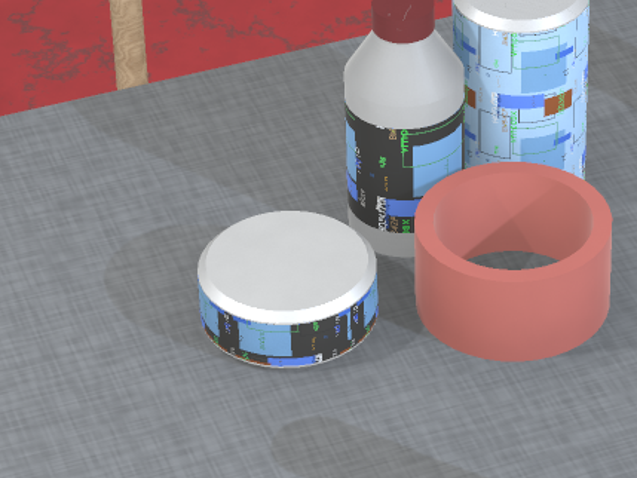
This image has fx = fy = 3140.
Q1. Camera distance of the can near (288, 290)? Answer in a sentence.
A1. The z-distance from the camera to the can near (288, 290) is 4.8 feet.

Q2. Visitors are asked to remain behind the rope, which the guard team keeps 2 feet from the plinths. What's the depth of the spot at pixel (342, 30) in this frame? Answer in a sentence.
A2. Measured from the camera, the spot at pixel (342, 30) is 10.8 feet away.

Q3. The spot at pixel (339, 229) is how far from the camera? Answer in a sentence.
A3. The spot at pixel (339, 229) is at a depth of 4.9 feet.

